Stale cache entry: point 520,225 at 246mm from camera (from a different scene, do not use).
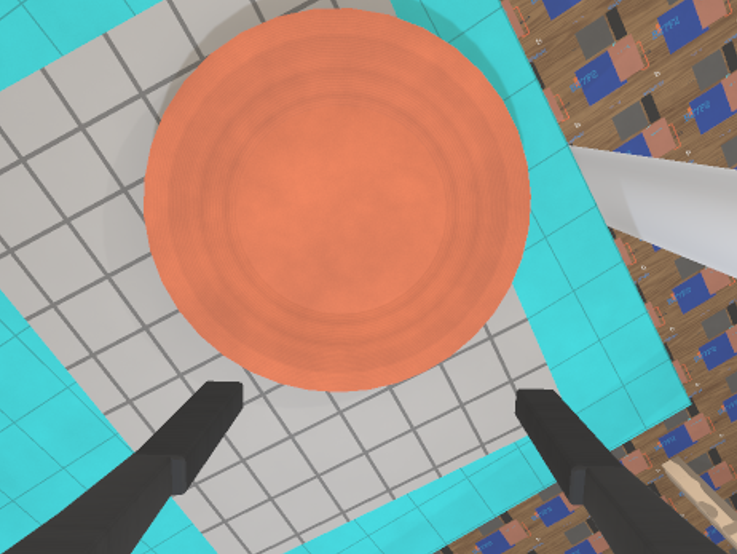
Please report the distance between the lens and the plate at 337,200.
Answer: Roughly 334mm.
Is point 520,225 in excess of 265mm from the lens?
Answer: Yes.
